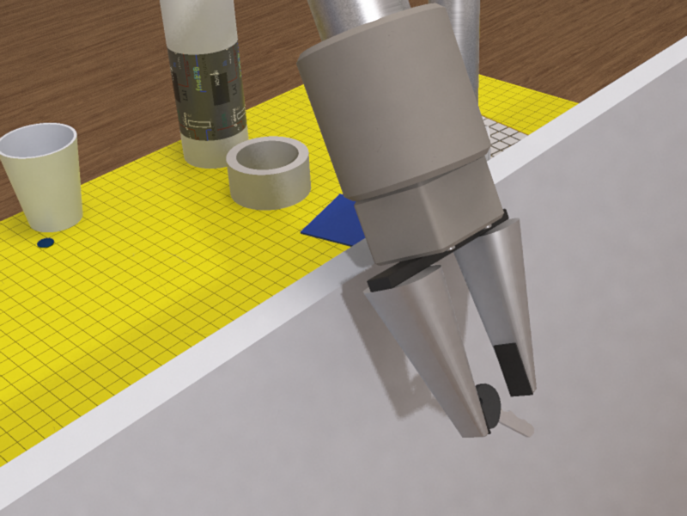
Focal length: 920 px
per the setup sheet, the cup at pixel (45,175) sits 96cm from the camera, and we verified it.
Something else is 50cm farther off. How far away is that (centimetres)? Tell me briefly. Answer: That would be 146cm.
